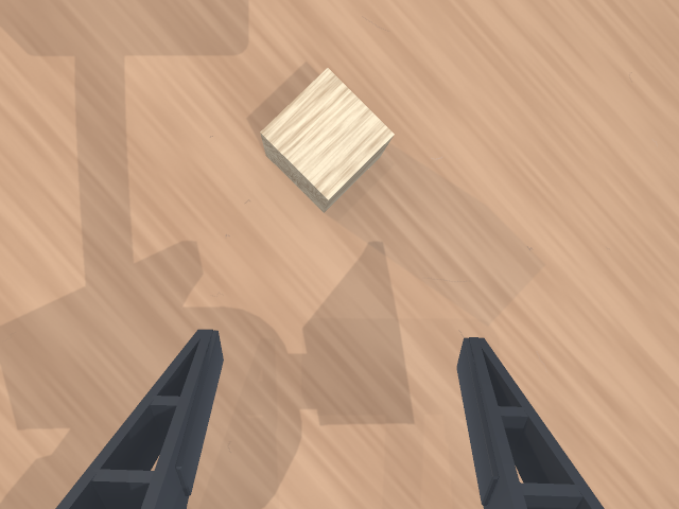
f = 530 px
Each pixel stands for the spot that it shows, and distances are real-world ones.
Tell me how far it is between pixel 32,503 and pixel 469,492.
6.9in
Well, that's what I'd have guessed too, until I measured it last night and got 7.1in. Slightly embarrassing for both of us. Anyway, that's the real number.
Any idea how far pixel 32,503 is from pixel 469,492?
7.1in
